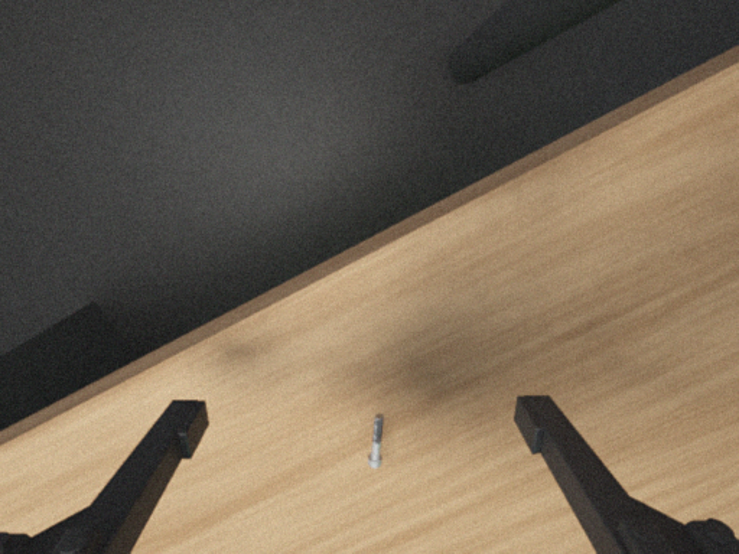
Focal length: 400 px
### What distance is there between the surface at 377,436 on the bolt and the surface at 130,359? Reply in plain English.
I'd say 119.3 centimeters.

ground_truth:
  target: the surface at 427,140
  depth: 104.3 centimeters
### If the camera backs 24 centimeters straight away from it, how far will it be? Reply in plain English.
That comes to 128.3 centimeters.

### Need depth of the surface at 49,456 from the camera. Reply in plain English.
17 centimeters from the camera.

